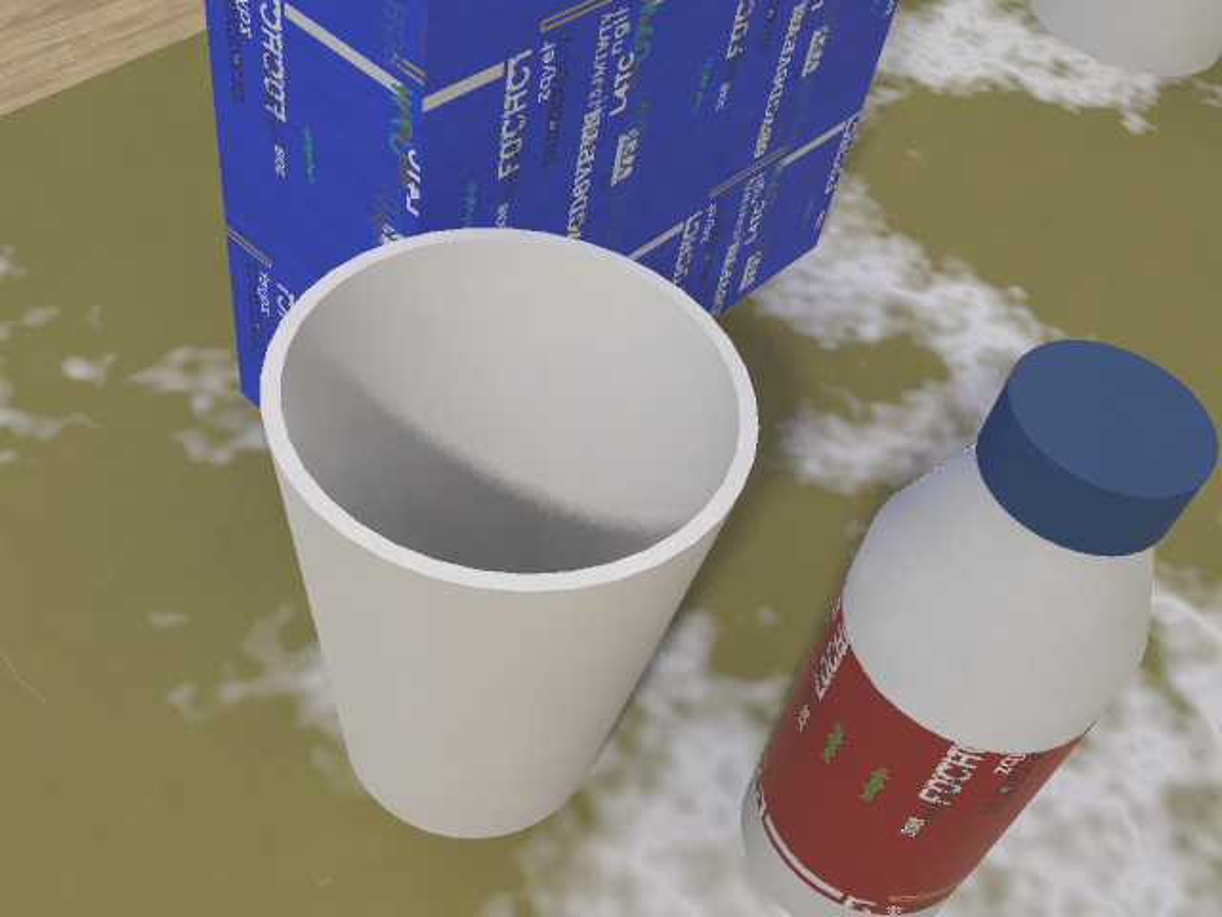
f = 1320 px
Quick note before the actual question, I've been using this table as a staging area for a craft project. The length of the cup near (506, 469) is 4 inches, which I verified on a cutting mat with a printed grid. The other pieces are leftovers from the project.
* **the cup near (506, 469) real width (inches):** 3
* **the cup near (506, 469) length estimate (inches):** 4
